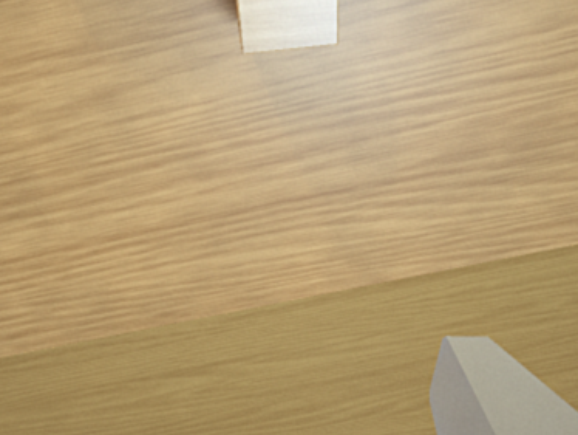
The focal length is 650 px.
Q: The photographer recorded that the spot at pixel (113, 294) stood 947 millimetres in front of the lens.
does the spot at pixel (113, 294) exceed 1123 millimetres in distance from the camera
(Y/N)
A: N
